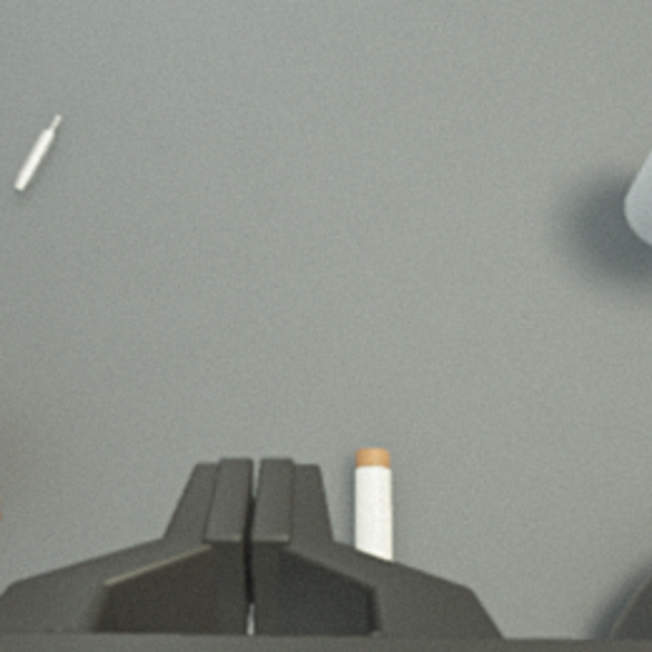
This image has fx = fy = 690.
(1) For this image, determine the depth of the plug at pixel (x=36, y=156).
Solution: 39.6 centimeters
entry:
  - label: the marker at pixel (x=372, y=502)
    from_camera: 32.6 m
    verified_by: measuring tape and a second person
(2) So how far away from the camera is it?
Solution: Roughly 32.6 centimeters. The 32.6 m figure must have the wrong number or unit.
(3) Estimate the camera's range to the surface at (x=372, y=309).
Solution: 37.7 centimeters
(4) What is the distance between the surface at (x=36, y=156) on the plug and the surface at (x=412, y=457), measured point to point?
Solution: 27.2 centimeters
